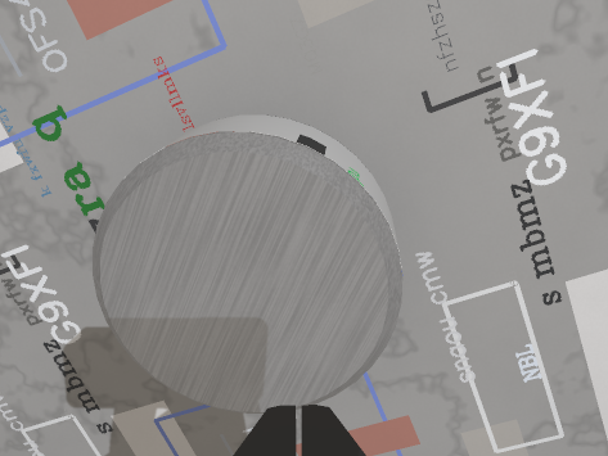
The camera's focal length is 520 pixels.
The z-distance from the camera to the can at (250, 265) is 13.6 centimetres.
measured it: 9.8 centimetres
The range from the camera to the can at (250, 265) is 9.8 centimetres.
